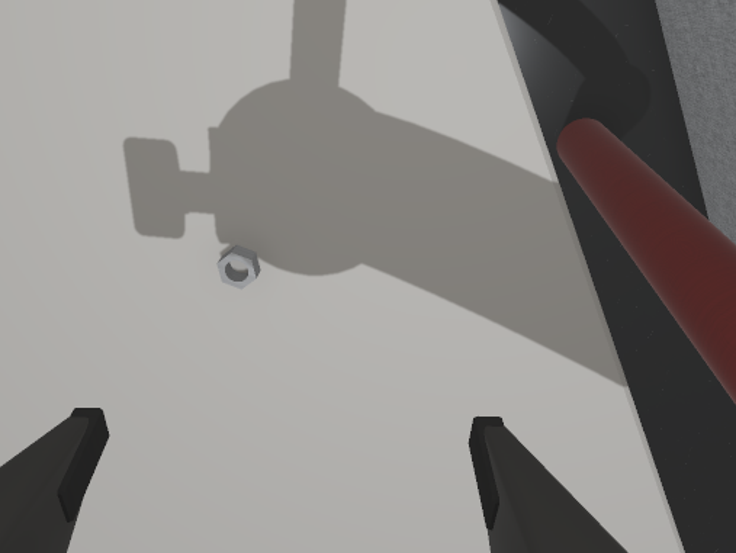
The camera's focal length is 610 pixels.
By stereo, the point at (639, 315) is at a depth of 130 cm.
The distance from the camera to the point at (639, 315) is 130 cm.
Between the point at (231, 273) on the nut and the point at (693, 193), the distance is 117 cm.
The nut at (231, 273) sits 23 cm from the camera.
